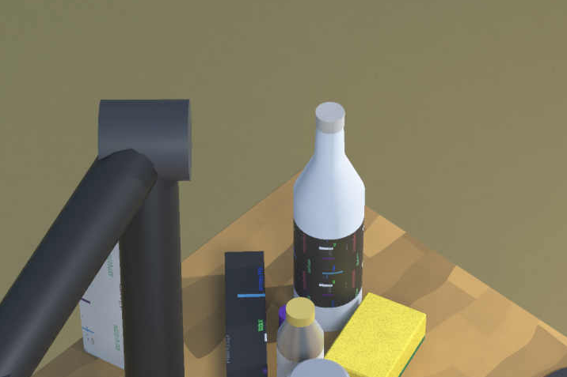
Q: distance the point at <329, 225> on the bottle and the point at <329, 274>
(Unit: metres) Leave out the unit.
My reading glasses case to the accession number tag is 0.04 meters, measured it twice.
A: 0.08
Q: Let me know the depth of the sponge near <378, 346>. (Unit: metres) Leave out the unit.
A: 2.4
